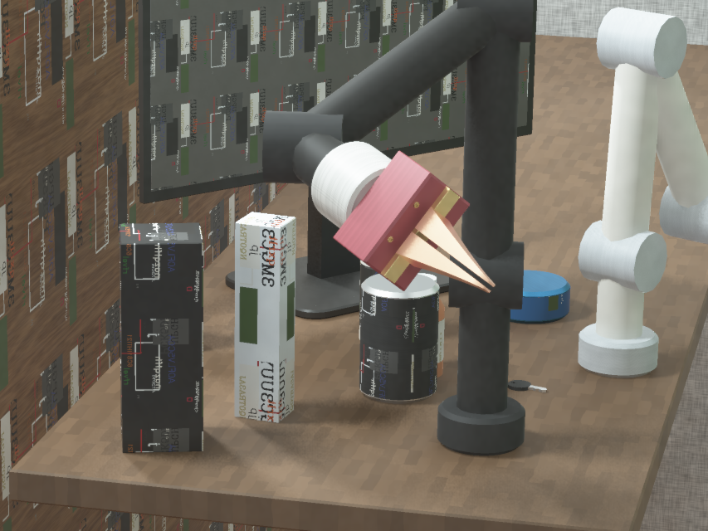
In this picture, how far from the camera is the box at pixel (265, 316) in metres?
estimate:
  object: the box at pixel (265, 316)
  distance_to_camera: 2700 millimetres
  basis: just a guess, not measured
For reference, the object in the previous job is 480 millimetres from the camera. 2.39 m
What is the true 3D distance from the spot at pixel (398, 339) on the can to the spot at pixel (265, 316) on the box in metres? 0.14 m
